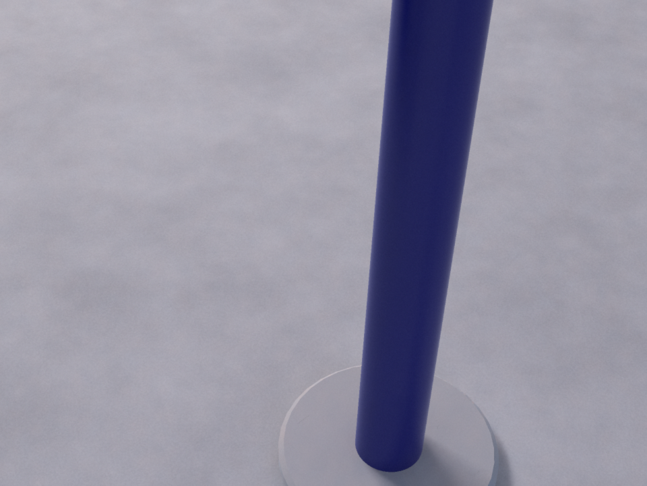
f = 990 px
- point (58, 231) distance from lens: 469 mm
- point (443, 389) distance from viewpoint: 393 mm
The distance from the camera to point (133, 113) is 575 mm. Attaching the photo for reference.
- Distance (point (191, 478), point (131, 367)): 65 mm
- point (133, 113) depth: 575 mm
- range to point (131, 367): 431 mm
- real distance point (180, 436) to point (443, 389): 111 mm
